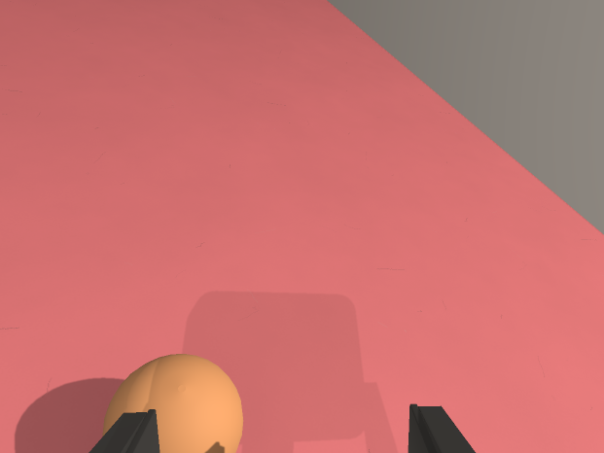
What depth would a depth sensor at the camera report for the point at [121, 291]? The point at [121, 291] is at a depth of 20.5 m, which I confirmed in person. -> Roughly 20.5 cm. The 20.5 m figure must have the wrong number or unit.
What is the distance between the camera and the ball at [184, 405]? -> The camera is 13.1 cm from the ball at [184, 405].
